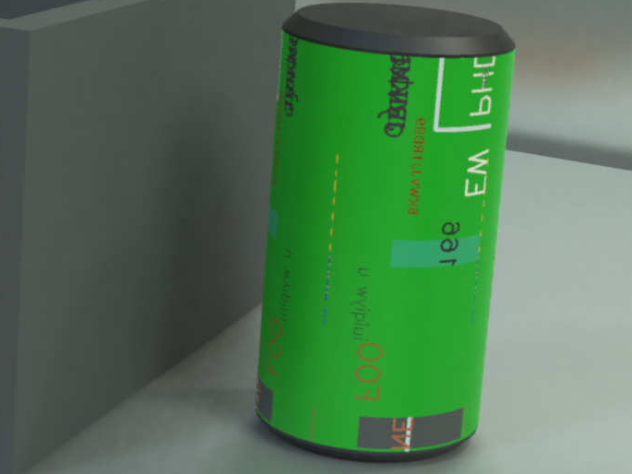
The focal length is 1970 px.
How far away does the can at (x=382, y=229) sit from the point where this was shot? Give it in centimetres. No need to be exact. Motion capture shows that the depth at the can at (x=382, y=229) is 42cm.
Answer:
42cm
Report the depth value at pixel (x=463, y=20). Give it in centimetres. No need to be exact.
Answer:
Around 44cm
